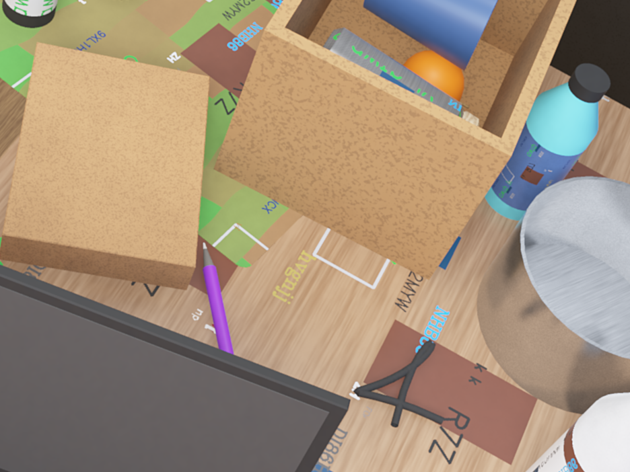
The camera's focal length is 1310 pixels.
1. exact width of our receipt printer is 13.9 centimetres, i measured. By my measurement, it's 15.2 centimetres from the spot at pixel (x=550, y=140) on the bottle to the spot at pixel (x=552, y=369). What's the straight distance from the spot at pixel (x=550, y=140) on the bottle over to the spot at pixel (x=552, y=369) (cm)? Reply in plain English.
15.2 cm
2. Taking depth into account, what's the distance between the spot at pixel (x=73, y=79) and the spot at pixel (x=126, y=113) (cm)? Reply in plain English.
I get 4.1 cm.
